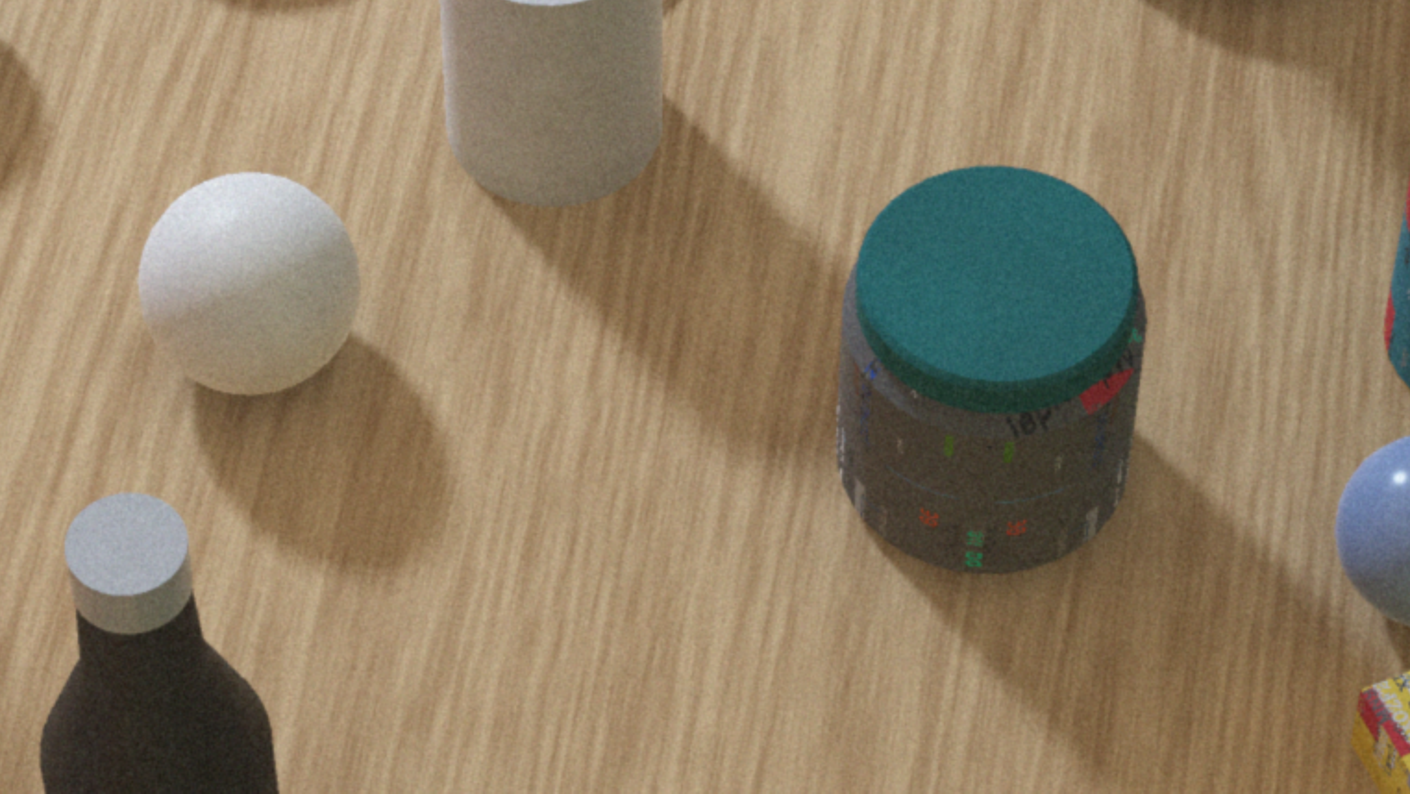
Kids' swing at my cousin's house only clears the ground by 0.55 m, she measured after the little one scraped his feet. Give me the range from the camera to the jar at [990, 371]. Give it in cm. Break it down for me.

True size ≈ 8.6 cm
Edge pixels: (841, 353), (1139, 386)
Size in the image = √((1139 − 841)² + (386 − 353)²) = 300 px
Focal length ≈ 5120 px
Distance from the camera = focal length × true size ÷ size in the image = 5120 × 8.6 ÷ 300 = 146.8 cm
